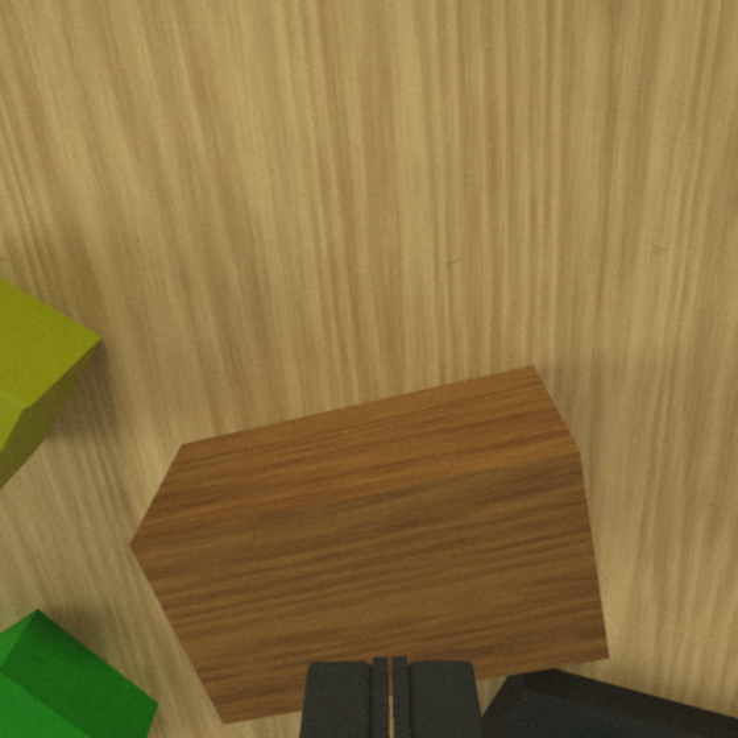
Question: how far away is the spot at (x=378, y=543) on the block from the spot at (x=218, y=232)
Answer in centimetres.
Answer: 7.3

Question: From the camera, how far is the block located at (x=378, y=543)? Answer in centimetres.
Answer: 12.4

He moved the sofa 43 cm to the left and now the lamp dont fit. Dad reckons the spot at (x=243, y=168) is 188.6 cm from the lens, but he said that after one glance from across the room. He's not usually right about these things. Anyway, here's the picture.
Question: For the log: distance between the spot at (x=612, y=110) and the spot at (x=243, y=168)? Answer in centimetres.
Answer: 7.4

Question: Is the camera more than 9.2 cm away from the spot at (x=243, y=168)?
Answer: yes

